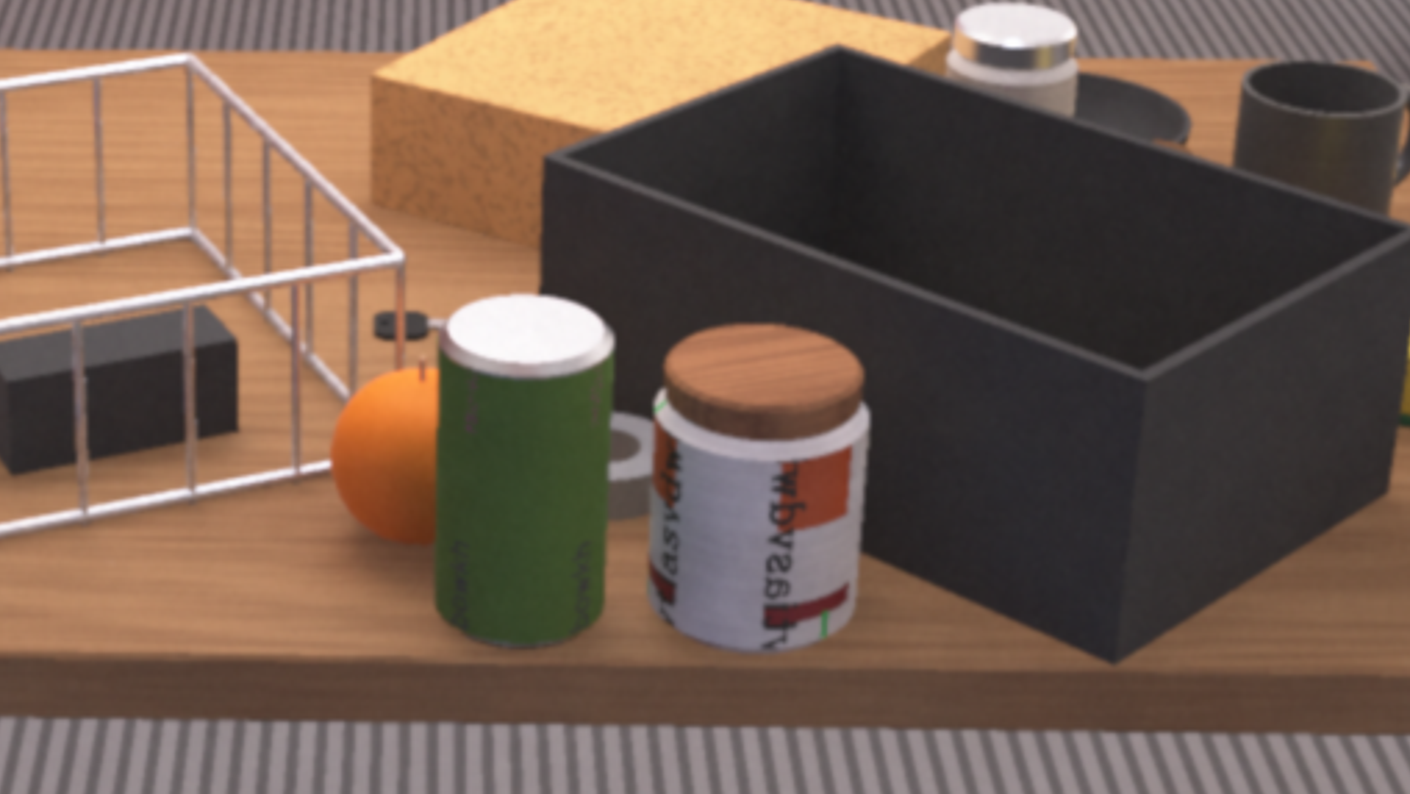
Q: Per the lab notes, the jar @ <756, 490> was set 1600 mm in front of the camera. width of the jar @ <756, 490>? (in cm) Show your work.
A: Distance = 160.0 cm (given)
Edge pixels: (653, 481), (860, 497)
Size in the image = √((860 - 653)² + (497 - 481)²) = 208 px
Focal length ≈ 3220 px
True size = distance × size in the image / focal length = 160.0 × 208 / 3220 = 10.3 cm
